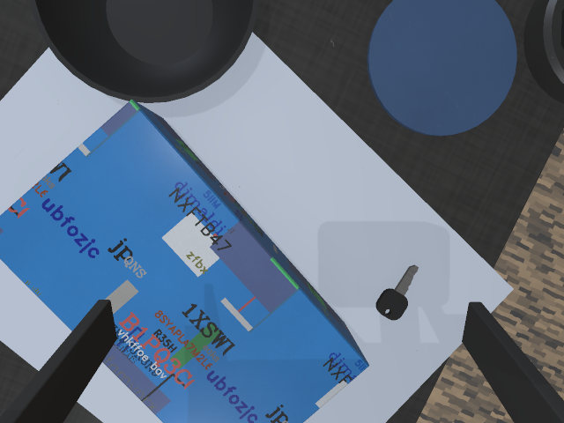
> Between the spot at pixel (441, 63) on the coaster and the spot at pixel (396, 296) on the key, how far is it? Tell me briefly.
Roughly 15.4 cm in a straight line.
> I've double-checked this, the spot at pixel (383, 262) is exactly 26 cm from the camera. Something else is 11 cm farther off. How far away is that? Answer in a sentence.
It works out to 37 cm.
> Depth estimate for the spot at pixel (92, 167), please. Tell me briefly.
18.4 cm from the camera.
